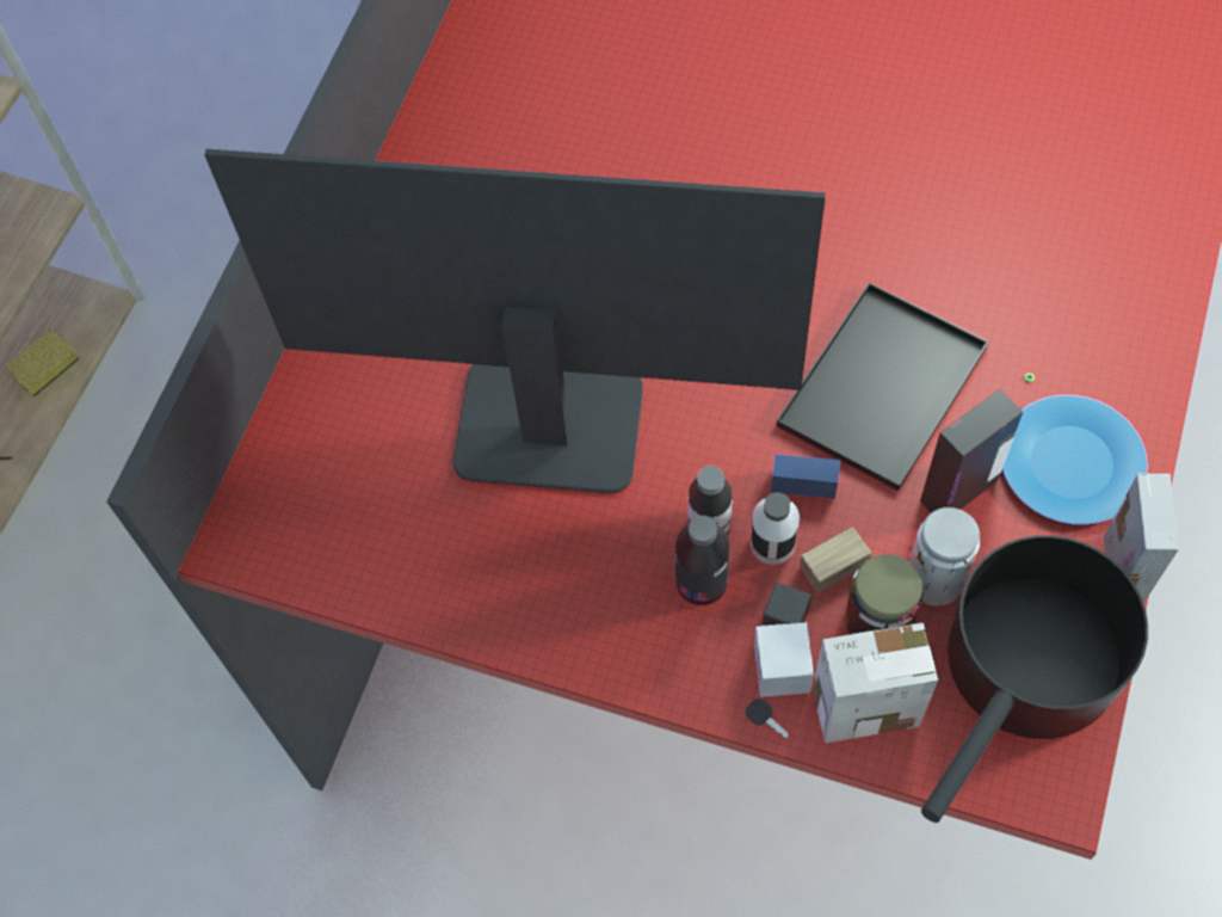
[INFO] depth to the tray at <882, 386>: 2.07 metres
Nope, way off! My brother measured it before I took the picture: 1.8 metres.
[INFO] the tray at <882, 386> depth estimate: 1.8 metres
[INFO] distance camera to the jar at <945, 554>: 1.59 metres
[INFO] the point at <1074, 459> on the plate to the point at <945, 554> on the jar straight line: 0.25 metres
